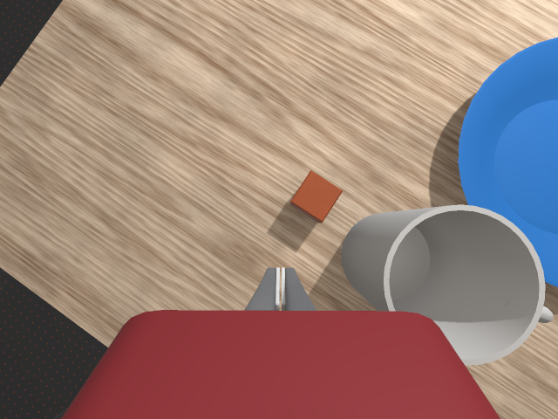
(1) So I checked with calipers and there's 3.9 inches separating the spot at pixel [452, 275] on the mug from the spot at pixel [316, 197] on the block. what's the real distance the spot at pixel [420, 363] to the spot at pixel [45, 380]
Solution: 55 inches
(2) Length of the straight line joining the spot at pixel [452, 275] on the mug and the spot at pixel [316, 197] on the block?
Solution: 3.9 inches
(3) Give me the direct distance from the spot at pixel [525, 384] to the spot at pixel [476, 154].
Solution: 6.7 inches
